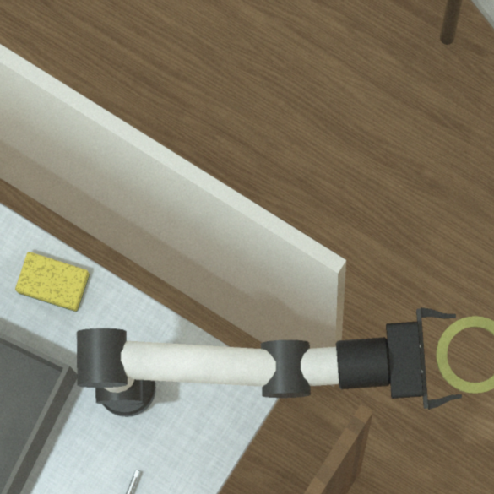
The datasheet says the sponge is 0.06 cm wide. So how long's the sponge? Around 0.1 m.
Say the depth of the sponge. Around 3.46 m.
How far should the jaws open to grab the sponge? That 0.06 cm doesn't fit this picture. I'd estimate 0.06 m.
